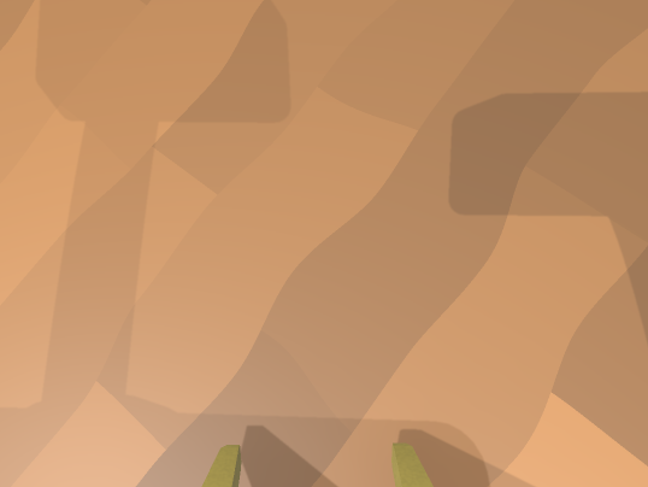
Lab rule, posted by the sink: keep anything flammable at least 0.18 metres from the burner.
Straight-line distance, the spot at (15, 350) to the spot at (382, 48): 0.116 metres.
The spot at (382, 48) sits 0.145 metres from the camera.
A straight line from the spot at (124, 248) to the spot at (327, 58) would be 0.07 metres long.
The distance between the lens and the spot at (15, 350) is 0.128 metres.
